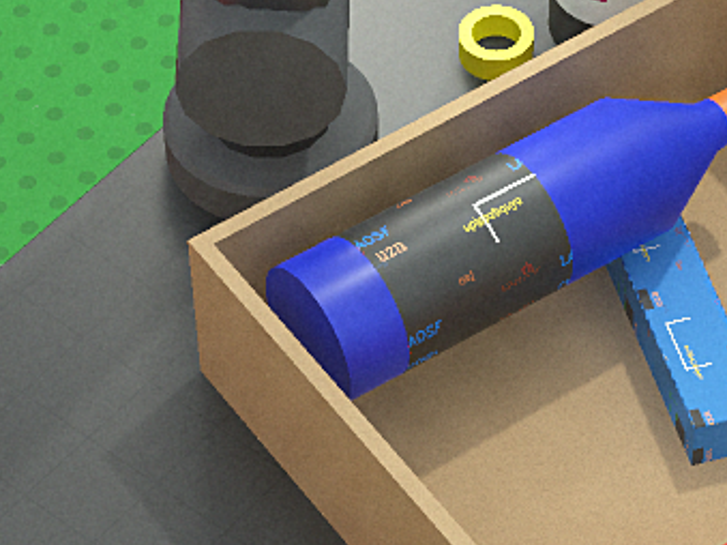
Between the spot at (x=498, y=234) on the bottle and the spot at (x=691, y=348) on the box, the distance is 0.5 ft.
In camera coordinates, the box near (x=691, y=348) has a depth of 6.6 ft.
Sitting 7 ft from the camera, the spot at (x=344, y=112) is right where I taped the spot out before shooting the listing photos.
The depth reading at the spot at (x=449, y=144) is 6.7 ft.
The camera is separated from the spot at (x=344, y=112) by 7 ft.
